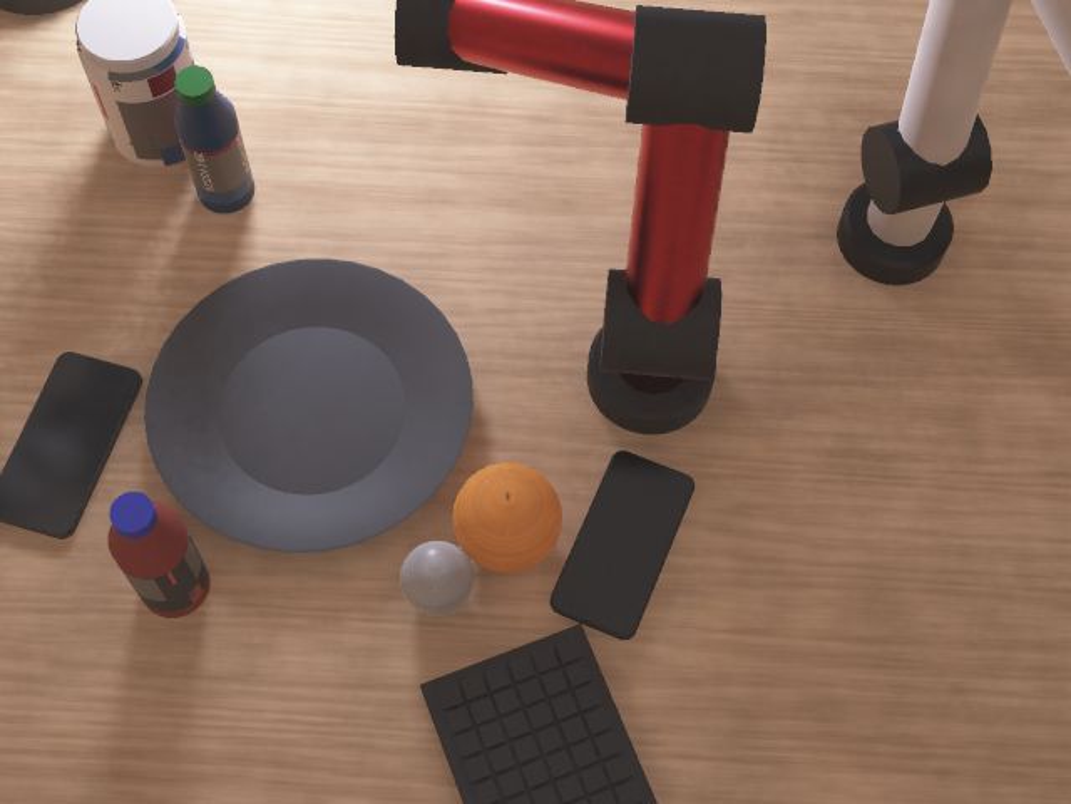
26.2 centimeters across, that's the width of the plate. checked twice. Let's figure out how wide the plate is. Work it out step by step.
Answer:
Actual size = 26.2 cm (your figure)
There's nothing to calculate: the width is 26.2 cm.
